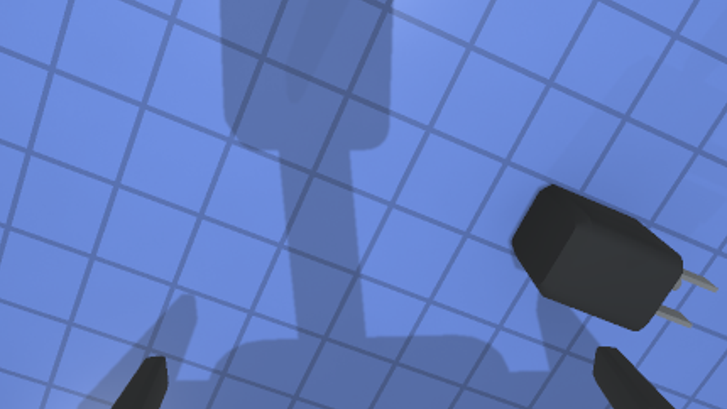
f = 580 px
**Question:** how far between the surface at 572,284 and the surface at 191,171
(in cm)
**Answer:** About 11.2cm.

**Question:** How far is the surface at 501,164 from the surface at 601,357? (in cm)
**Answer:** About 6.1cm.

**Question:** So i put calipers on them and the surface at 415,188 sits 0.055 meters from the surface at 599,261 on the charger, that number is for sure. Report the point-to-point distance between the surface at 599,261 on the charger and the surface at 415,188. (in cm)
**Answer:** 5.5cm.

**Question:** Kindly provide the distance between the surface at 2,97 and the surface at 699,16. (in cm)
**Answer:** About 19.8cm.

